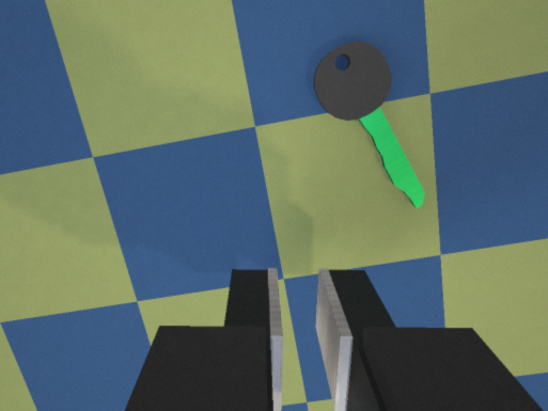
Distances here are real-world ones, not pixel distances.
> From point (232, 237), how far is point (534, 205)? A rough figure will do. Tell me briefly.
3 inches or so.
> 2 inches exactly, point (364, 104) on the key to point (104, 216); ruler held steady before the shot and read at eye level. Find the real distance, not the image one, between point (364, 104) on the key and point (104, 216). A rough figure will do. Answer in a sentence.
It comes to 2 inches.
